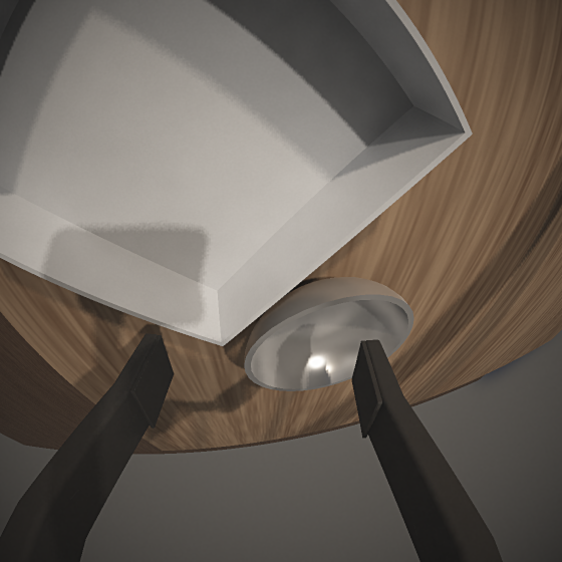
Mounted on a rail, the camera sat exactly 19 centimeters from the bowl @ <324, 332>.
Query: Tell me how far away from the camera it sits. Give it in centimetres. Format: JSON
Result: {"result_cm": 19}
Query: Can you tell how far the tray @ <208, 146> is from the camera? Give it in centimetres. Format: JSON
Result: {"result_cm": 9}
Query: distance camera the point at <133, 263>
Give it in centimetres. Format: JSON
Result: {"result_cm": 11.1}
